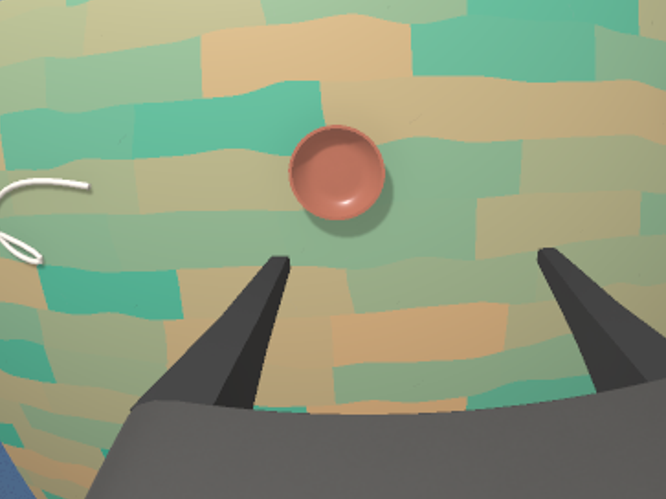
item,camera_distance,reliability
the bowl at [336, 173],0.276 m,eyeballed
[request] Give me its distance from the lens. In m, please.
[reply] The camera is 0.385 m from the bowl at [336, 173].
